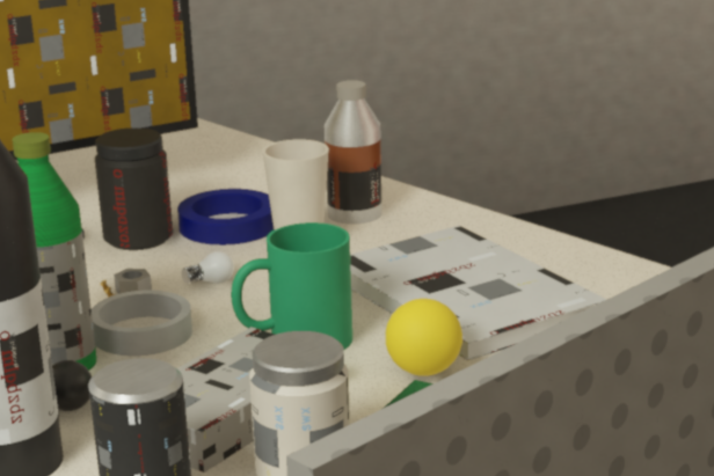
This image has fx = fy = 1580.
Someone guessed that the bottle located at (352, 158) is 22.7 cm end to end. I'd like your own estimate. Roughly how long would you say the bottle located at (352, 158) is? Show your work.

Distance from the camera ≈ 166.6 cm
Edges: (351, 80), (354, 224)
Apparent span = √((354 - 351)² + (224 - 80)²) = 144 px
Actual span = distance from the camera · apparent span / focal length = 166.6 · 144 / 1580 = 15.2 cm
